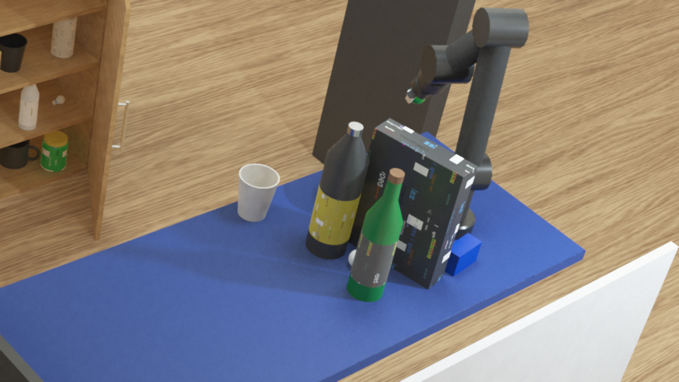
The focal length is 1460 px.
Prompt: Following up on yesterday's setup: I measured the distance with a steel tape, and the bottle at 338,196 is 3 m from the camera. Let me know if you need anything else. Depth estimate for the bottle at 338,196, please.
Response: 3 m

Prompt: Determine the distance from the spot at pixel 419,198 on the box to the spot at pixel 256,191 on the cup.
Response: 0.4 m

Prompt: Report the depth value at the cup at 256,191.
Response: 3.1 m

